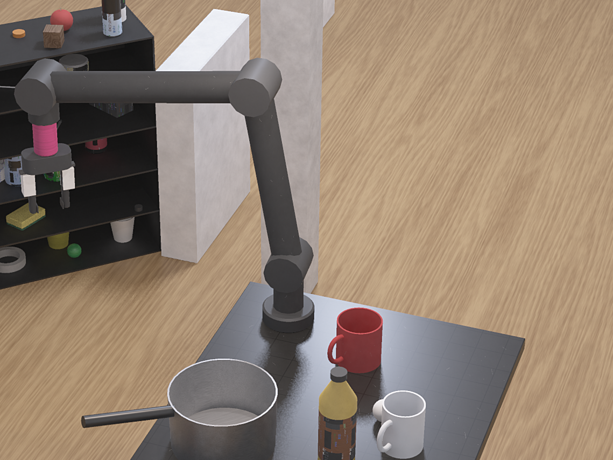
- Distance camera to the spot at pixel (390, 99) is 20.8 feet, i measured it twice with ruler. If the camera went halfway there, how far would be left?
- 10.4 feet.
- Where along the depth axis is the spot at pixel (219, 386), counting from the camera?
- 11 feet.
